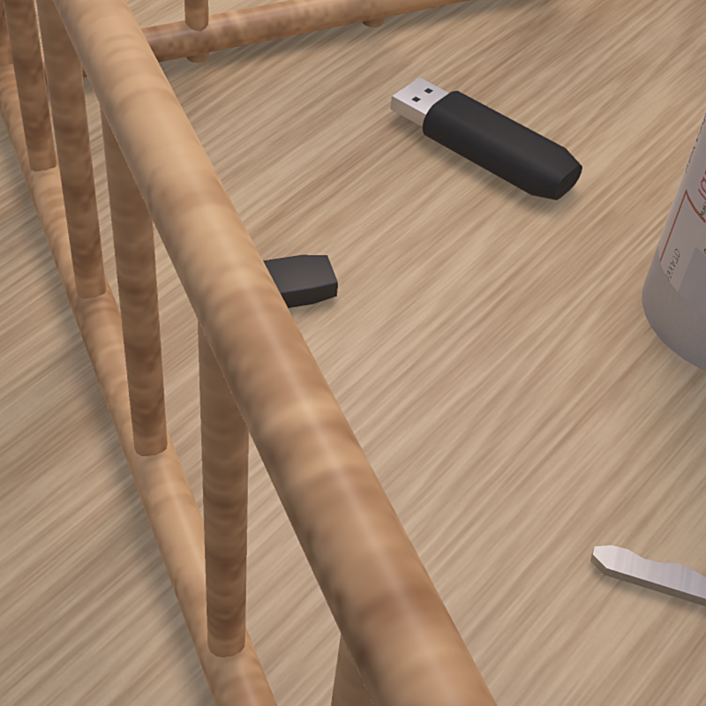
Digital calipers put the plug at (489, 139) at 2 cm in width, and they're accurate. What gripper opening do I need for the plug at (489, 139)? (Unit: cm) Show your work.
True size = 2.0 cm (given)
Answer: 2.0 cm
